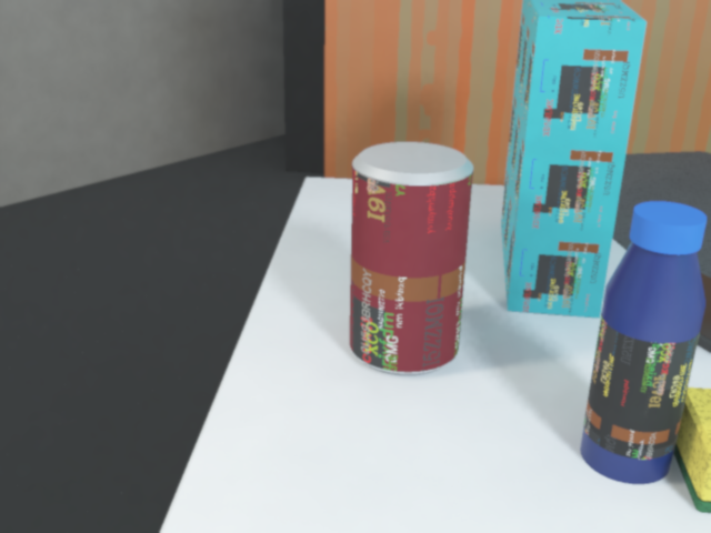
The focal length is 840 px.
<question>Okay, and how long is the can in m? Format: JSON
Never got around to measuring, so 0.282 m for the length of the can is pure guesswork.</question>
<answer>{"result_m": 0.132}</answer>
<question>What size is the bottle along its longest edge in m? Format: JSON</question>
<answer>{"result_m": 0.134}</answer>
